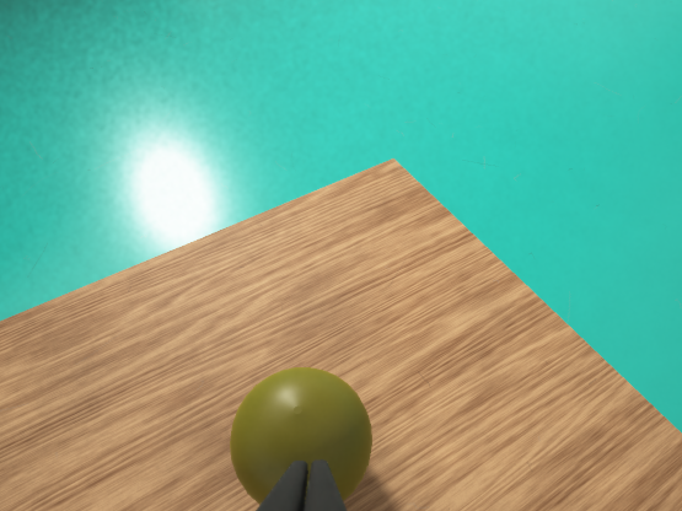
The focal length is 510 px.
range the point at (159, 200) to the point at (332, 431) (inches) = 8.5
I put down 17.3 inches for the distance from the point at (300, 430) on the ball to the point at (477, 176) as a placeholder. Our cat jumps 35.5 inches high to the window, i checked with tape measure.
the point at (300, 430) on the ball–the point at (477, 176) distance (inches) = 9.2
